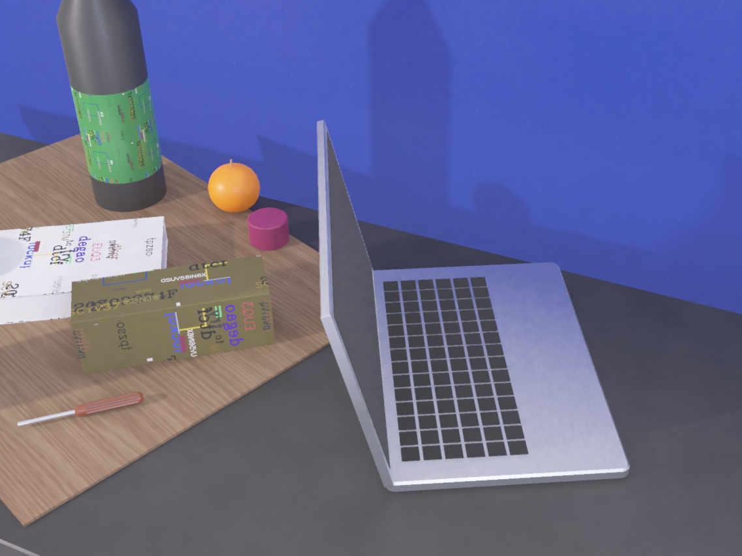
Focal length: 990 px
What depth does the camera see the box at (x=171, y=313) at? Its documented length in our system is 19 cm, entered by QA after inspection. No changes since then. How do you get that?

True span ≈ 19.0 cm (as stated)
Edges: (72, 328), (270, 298)
Span in pixels = √((270 - 72)² + (328 - 298)²) = 200 px
Distance = focal length × true span / span in pixels = 990 × 19.0 / 200 = 94.0 cm
